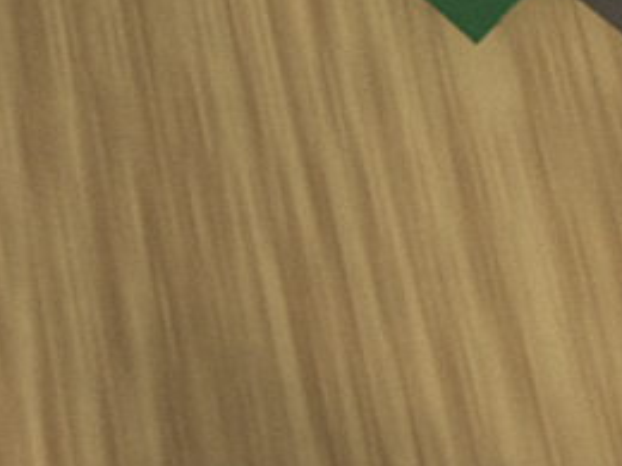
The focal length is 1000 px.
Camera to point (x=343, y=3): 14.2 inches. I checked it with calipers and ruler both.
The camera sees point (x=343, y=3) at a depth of 14.2 inches.
